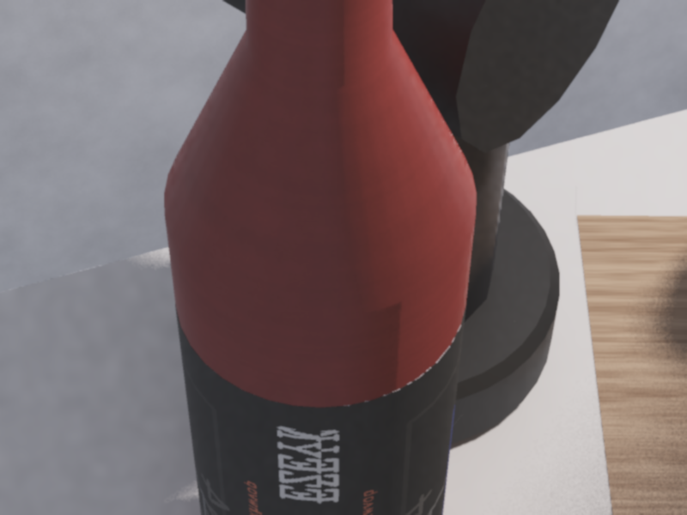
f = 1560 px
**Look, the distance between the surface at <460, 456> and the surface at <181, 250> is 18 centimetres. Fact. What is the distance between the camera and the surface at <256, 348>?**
roughly 31.2 centimetres

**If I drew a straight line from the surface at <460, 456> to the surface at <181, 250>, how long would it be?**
18 centimetres

